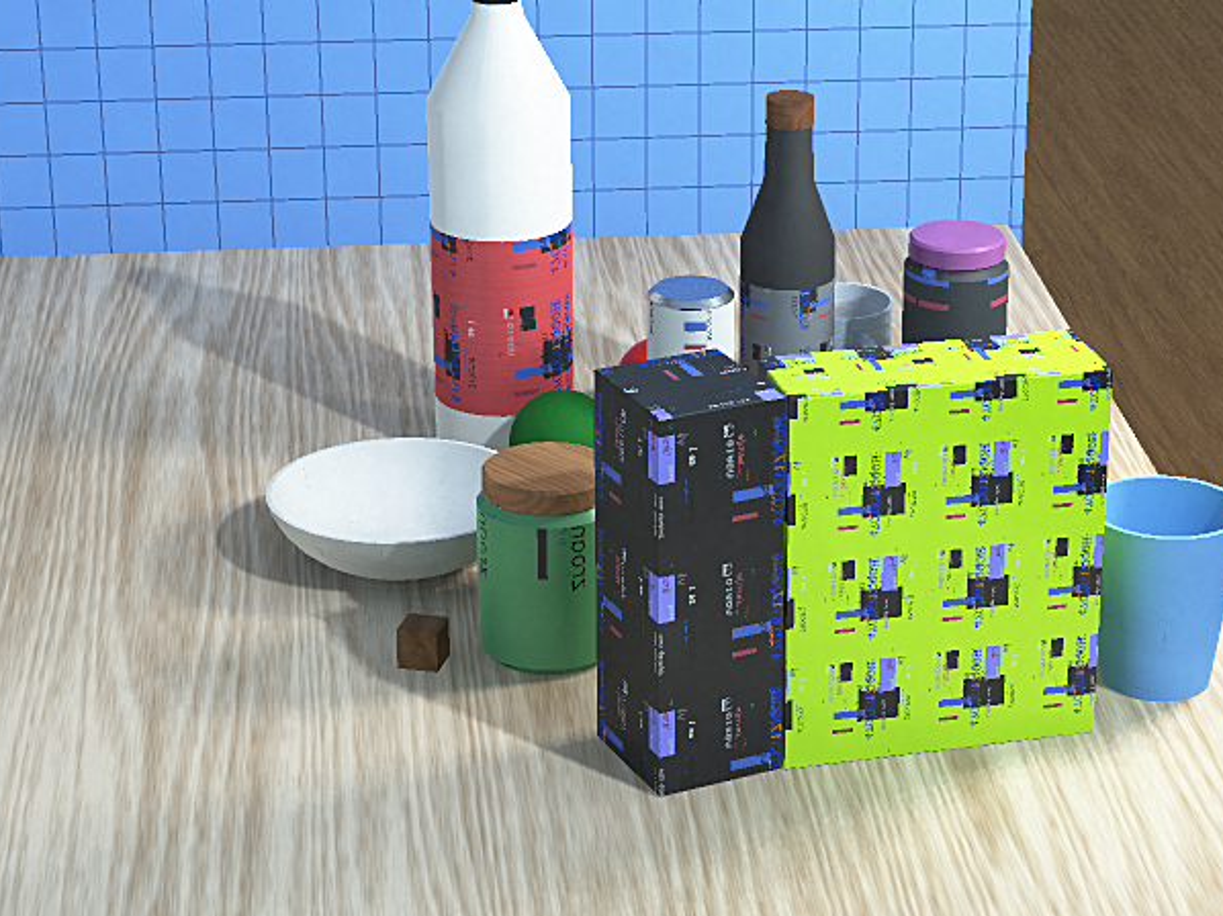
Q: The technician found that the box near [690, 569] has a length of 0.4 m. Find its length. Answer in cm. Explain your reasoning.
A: Real size ≈ 40.0 cm (your figure)
There's nothing to calculate: the length is 40.0 cm.
